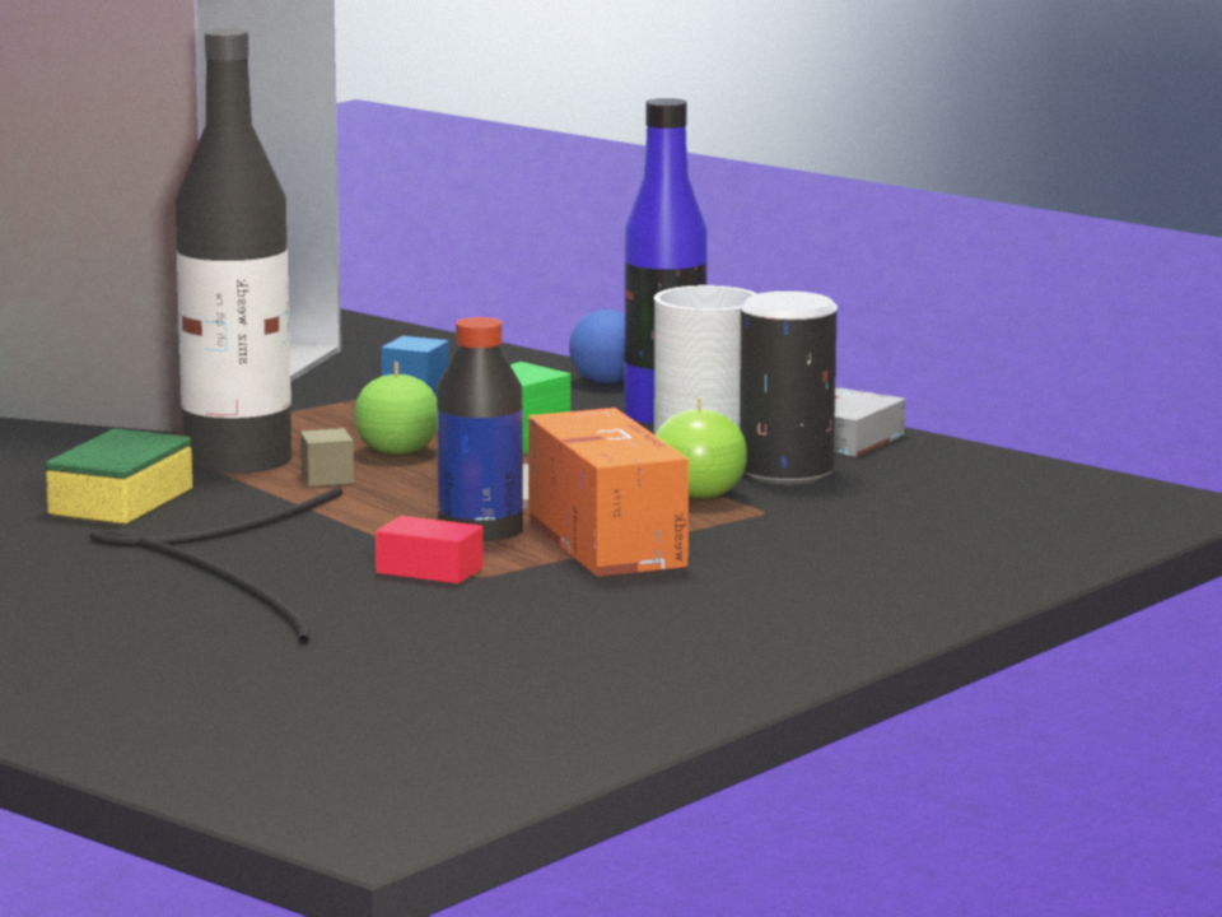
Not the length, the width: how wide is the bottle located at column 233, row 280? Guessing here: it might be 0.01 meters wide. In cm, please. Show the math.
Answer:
Distance from the camera: about 257.2 cm
Edges: (178, 252), (287, 249)
Size in the image = sqrt((287 - 178)^2 + (252 - 249)^2) = 109 px
Focal length: about 3750 px
True size = distance from the camera * size in the image / focal length = 257.2 * 109 / 3750 = 7.5 cm
